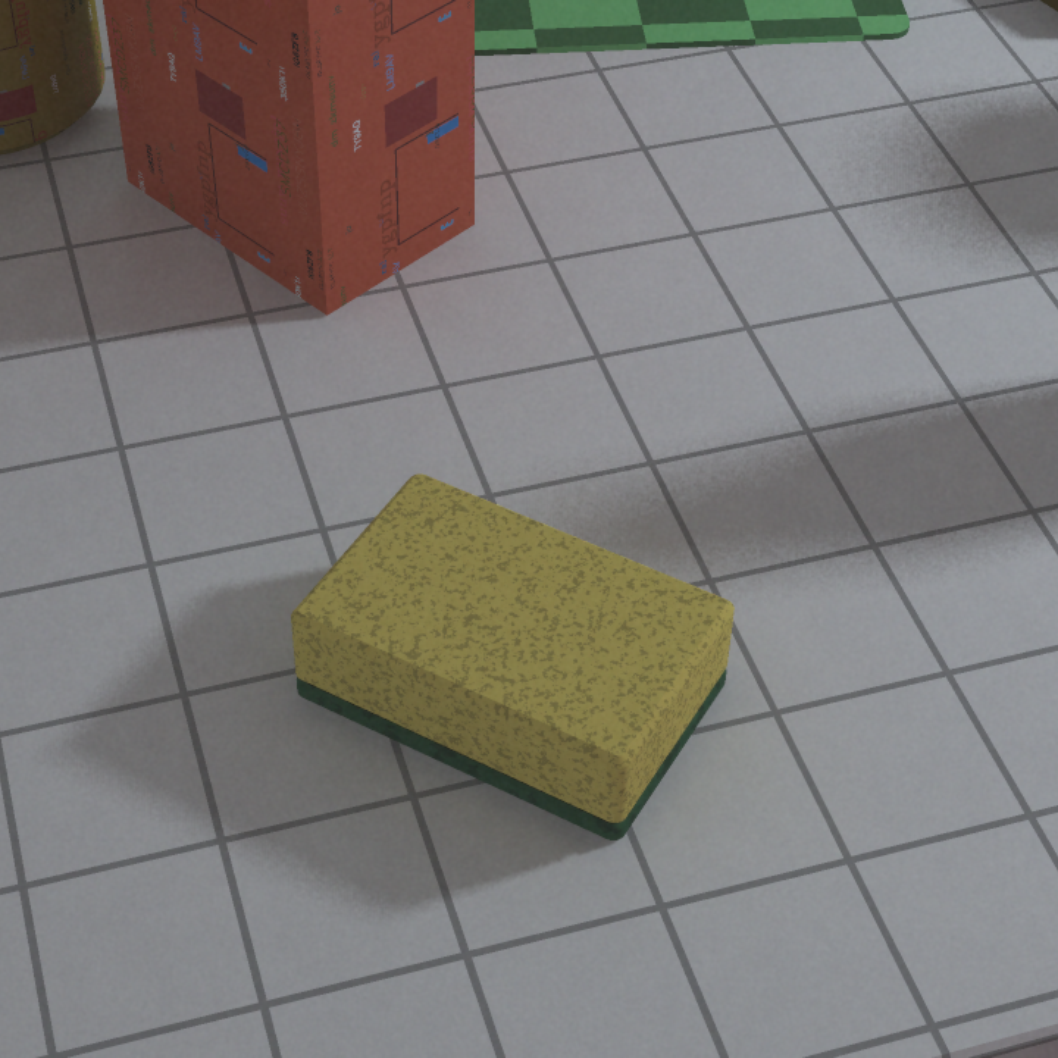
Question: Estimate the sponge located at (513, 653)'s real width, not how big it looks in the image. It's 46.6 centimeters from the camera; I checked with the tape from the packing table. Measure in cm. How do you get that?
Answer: Depth = 46.6 cm (given)
Opposite edges: (453, 766), (561, 533)
Apparent size = √((561 - 453)² + (766 - 533)²) = 257 px
Focal length ≈ 2190 px
Real size = depth · apparent size / focal length = 46.6 · 257 / 2190 = 5.5 cm
